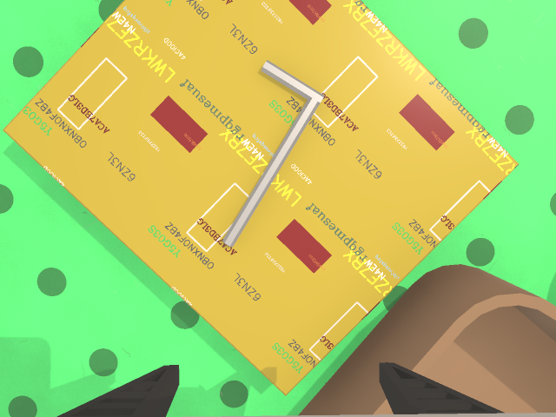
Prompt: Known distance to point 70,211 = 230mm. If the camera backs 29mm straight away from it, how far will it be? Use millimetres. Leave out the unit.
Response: 259

